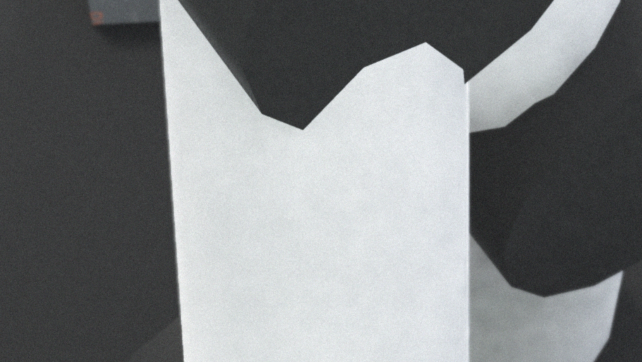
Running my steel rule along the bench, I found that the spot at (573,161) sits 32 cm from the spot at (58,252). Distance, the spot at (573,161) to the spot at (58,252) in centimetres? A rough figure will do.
32 cm

